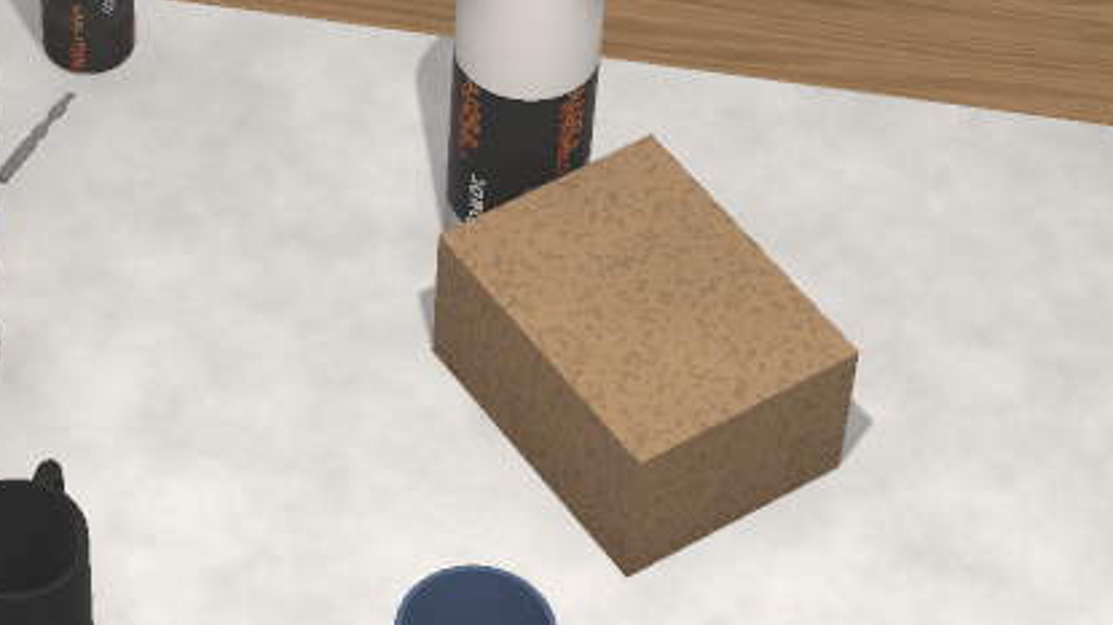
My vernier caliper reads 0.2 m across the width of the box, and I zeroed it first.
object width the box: 0.2 m
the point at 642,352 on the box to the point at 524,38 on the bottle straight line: 0.17 m
